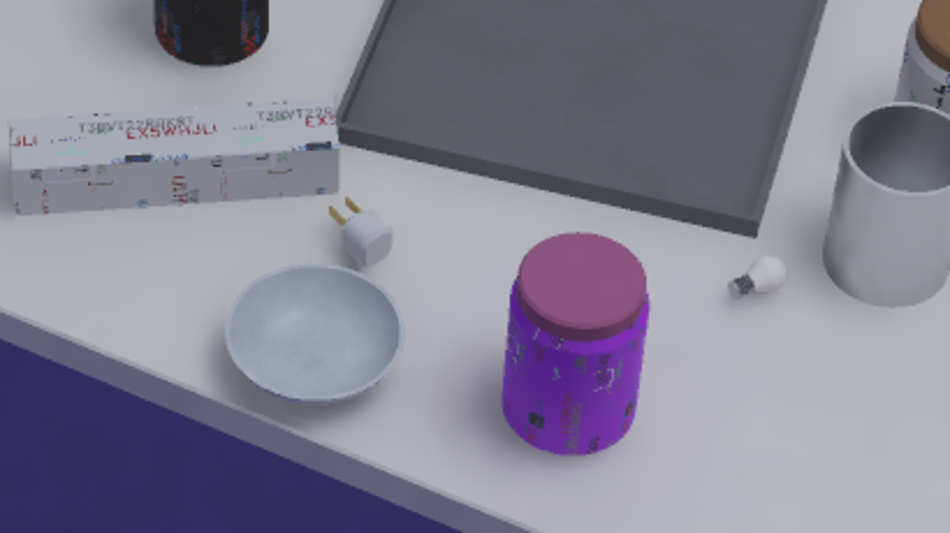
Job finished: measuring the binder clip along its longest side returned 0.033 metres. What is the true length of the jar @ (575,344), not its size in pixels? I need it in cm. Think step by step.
Distance from the camera ≈ 189.5 cm
Edge pixels: (564, 452), (586, 233)
Apparent size = √((586 − 564)² + (452 − 233)²) = 220 px
Focal length ≈ 3330 px
Actual size = distance from the camera × apparent size / focal length = 189.5 × 220 / 3330 = 12.5 cm
